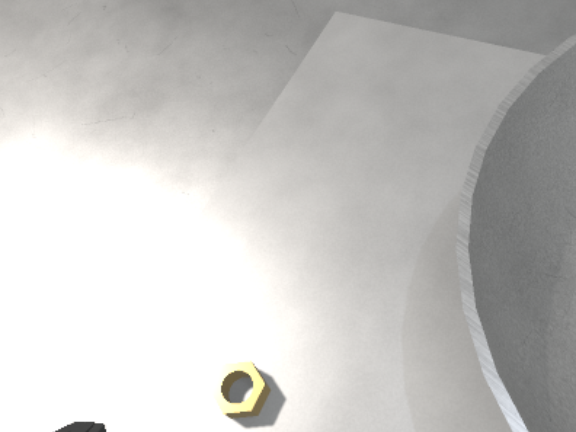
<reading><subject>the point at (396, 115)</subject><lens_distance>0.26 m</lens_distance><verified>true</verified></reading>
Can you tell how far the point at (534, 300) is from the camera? It's 0.179 m away.
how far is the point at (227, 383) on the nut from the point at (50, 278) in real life 0.108 m
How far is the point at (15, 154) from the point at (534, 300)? Straight line: 0.271 m.
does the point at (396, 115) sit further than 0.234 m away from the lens Yes
